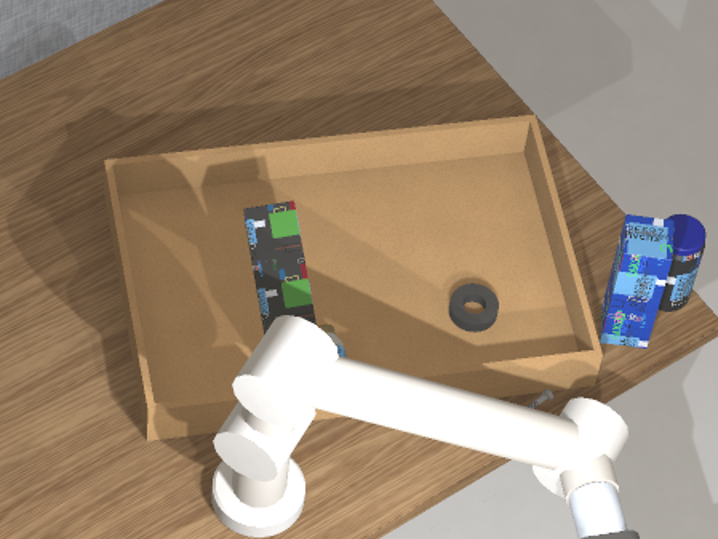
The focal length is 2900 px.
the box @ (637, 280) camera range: 3.76 m
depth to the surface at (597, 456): 3.64 m
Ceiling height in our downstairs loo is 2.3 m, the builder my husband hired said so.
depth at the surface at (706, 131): 4.9 m
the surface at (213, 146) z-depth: 4.03 m
